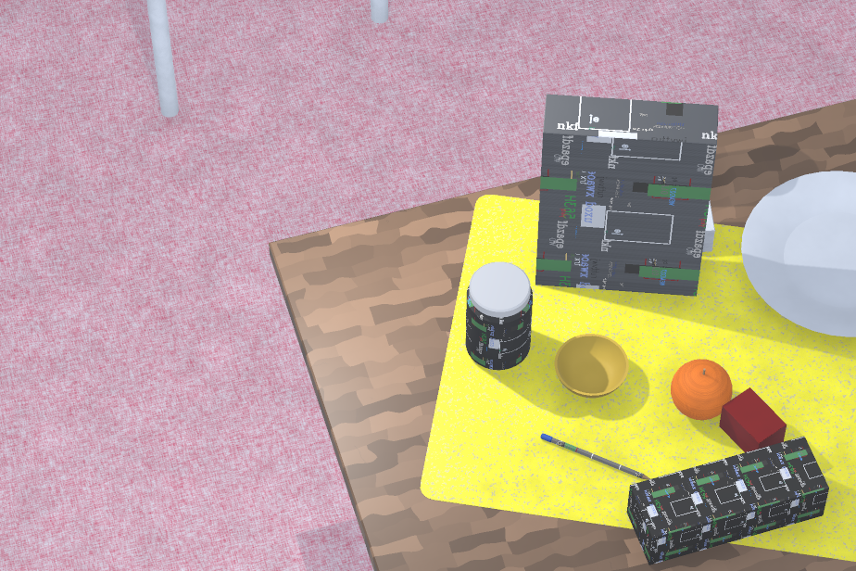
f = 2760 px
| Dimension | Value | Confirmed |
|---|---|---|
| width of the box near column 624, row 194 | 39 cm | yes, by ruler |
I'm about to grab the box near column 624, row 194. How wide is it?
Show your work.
Physical size ≈ 39.0 cm, as given
There's nothing to calculate: the width is 39.0 cm.
